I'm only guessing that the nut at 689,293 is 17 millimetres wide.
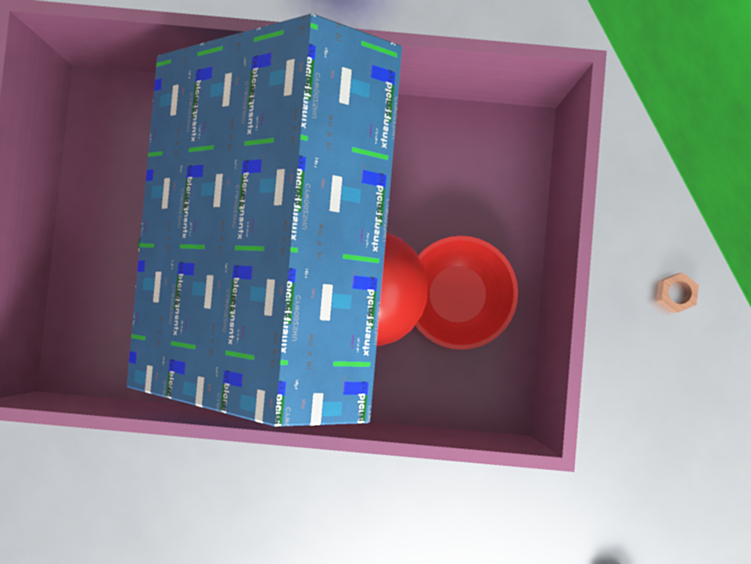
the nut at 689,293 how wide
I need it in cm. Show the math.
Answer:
Distance from the camera ≈ 66.4 cm
Endpoints: (657, 301), (698, 284)
Size in pixels = √((698 − 657)² + (301 − 284)²) = 44 px
Focal length ≈ 910 px
True size = distance from the camera × size in pixels / focal length = 66.4 × 44 / 910 = 3.2 cm
